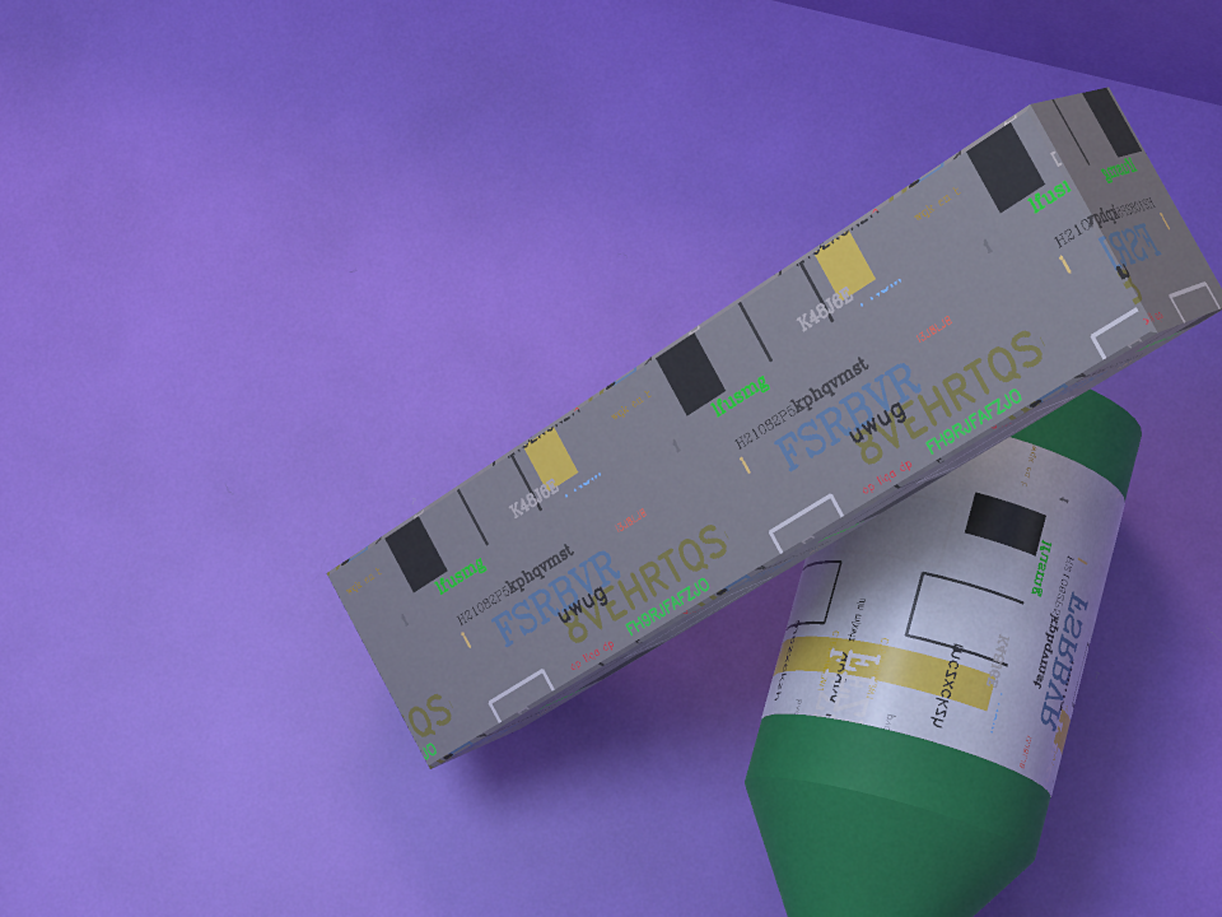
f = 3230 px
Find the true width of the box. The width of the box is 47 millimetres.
47 millimetres
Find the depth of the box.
About 589 millimetres
